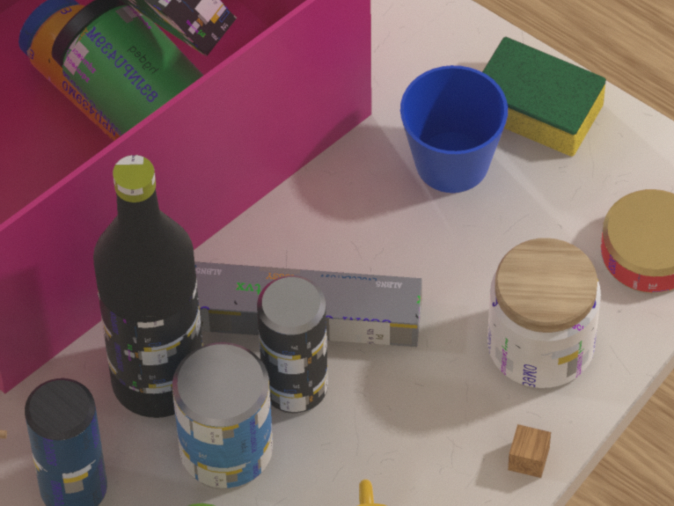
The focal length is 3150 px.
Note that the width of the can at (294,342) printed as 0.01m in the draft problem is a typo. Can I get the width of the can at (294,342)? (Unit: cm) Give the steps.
Depth ≈ 245.3 cm
Opposite edges: (260, 346), (326, 342)
Span in the image = √((326 - 260)² + (346 - 342)²) = 66 px
True span = depth · span in the image / focal length = 245.3 · 66 / 3150 = 5.1 cm
